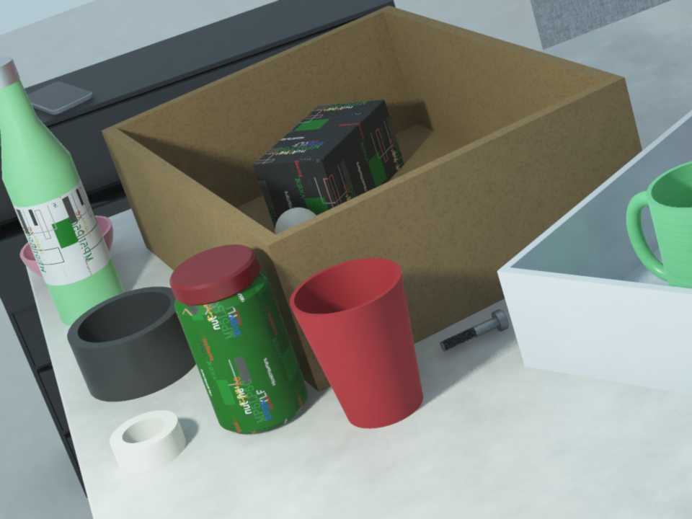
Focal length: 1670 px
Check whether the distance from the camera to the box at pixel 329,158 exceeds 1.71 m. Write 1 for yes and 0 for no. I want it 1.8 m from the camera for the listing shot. 0
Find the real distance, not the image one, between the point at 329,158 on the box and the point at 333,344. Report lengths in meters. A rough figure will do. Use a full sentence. The 3D distance between the point at 329,158 on the box and the point at 333,344 comes to 0.36 m.
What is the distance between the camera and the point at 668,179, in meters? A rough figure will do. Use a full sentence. The distance from the camera to the point at 668,179 is 1.1 m.
